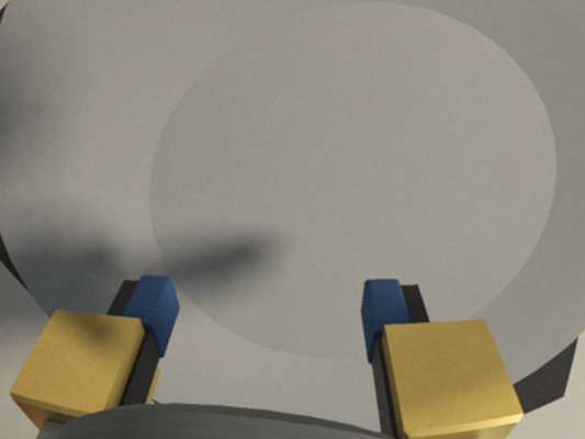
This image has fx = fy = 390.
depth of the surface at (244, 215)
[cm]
Around 13.3 cm.
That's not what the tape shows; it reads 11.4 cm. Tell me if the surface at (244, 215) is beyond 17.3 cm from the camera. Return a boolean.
False
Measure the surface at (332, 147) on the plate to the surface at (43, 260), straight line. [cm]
Around 9.6 cm.
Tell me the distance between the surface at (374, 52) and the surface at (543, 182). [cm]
Around 7.1 cm.
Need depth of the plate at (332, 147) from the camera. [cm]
Around 10.2 cm.
